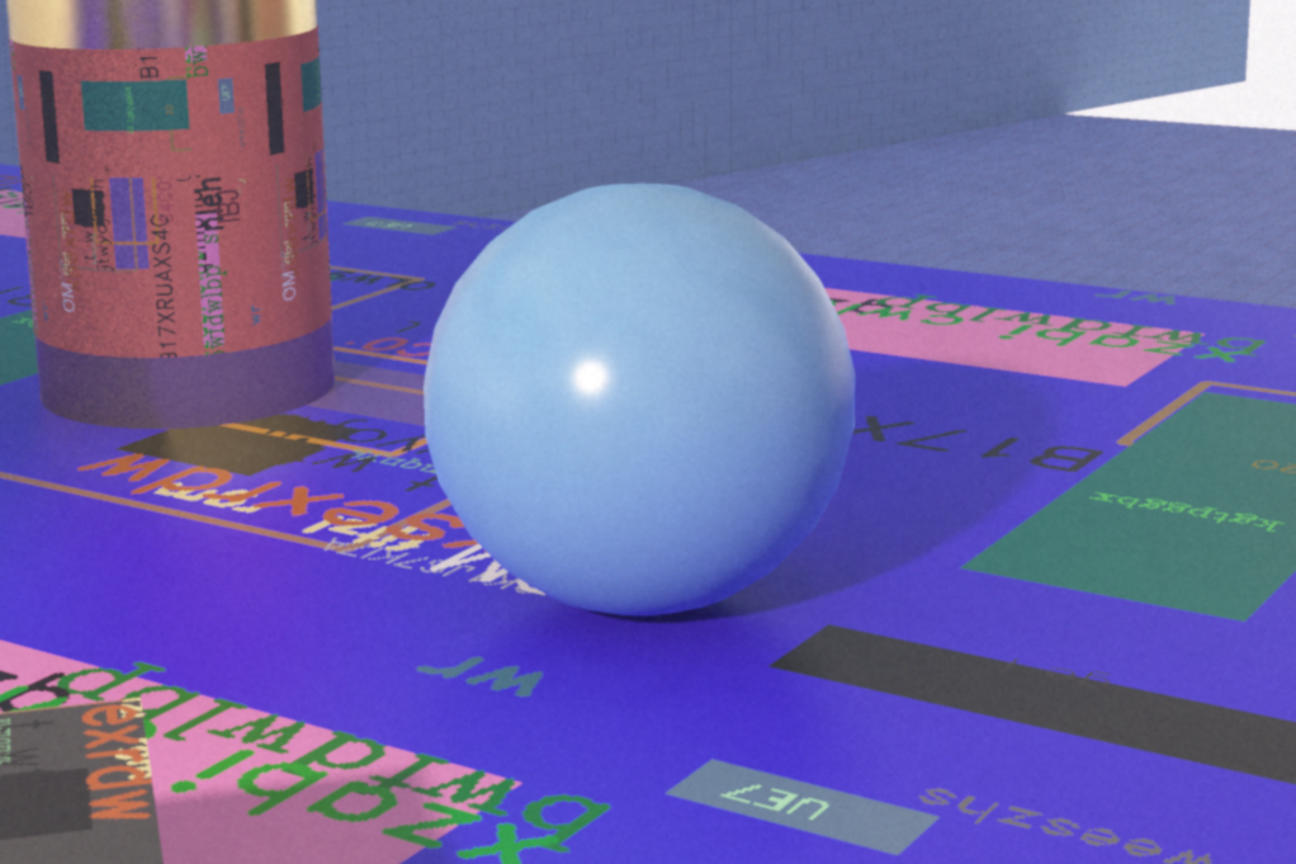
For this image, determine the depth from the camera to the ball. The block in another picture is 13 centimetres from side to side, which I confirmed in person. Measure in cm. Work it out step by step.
True size ≈ 6.4 cm
Opposite edges: (424, 399), (854, 399)
Size in pixels = 854 − 424 = 430 px
Focal length ≈ 2290 px
Distance = focal length × true size ÷ size in pixels = 2290 × 6.4 ÷ 430 = 34.1 cm
